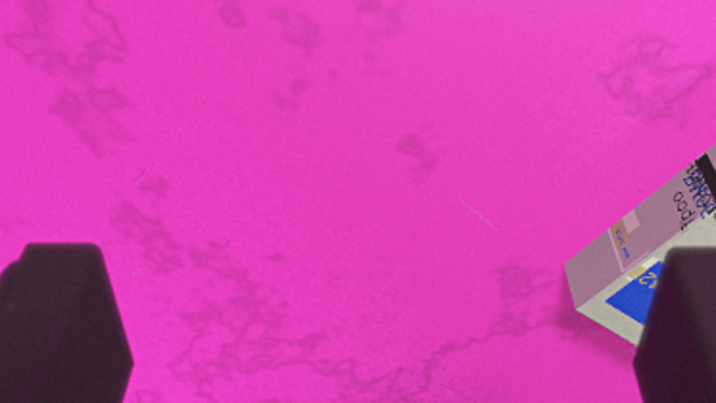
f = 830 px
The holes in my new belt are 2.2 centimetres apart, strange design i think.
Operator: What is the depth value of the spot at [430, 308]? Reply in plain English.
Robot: About 29.2 centimetres from the camera.
